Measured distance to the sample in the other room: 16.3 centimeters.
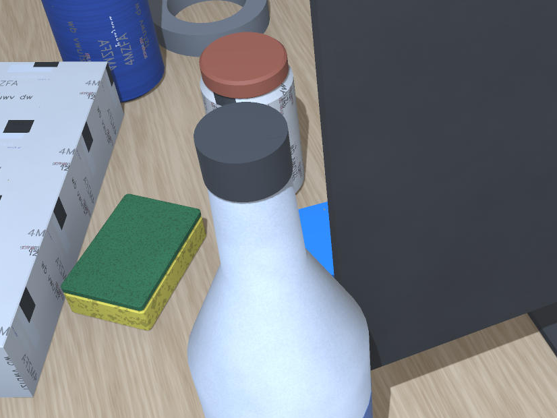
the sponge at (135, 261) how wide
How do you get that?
Distance from the camera ≈ 60.8 cm
Opposite edges: (96, 236), (177, 284)
Size in the image = sqrt((177 - 96)^2 + (284 - 236)^2) = 94 px
Focal length ≈ 860 px
Real size = distance from the camera * size in the image / focal length = 60.8 * 94 / 860 = 6.6 cm
